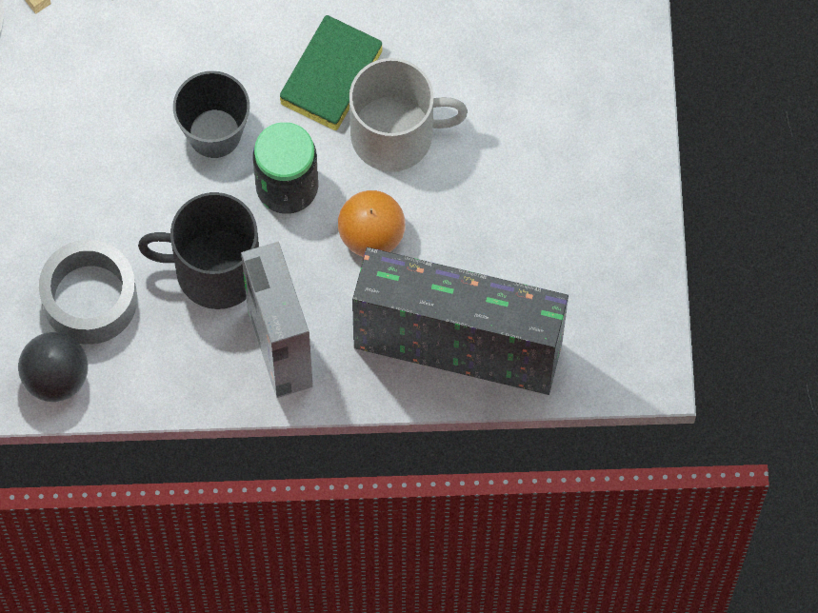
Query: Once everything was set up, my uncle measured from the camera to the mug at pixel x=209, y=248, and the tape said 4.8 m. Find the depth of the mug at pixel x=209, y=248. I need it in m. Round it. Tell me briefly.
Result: Based on your figure, 4.8 m.
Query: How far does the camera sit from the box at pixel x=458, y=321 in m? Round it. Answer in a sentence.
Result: The camera is 4.6 m from the box at pixel x=458, y=321.
